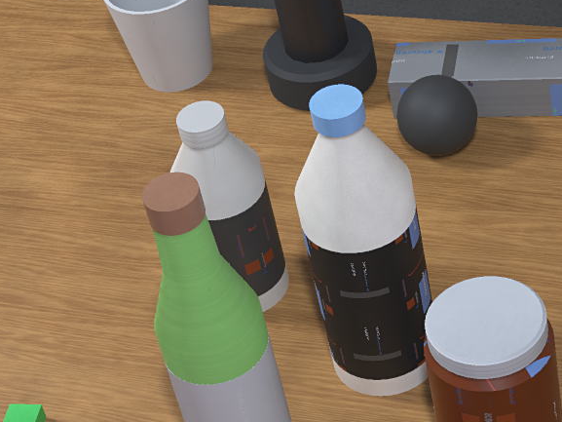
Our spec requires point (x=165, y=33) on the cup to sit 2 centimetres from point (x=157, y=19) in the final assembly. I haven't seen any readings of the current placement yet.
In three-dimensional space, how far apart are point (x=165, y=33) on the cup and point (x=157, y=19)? Estimated: 1.6 centimetres.
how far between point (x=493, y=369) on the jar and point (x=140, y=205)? Roughly 39.5 centimetres in a straight line.
